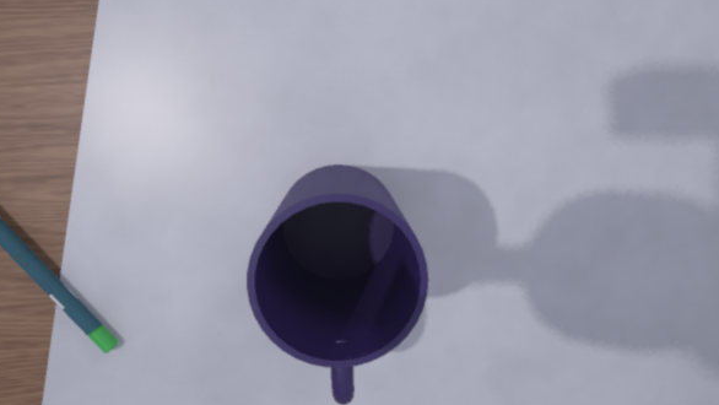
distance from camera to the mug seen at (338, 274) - 30.8 cm.
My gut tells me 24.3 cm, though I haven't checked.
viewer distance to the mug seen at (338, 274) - 30.8 cm.
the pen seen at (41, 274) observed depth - 29.6 cm.
